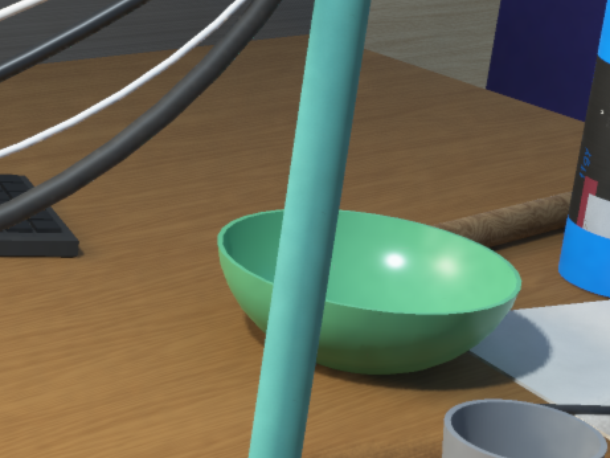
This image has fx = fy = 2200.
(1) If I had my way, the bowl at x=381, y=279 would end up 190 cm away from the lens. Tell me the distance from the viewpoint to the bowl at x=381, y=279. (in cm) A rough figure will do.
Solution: 138
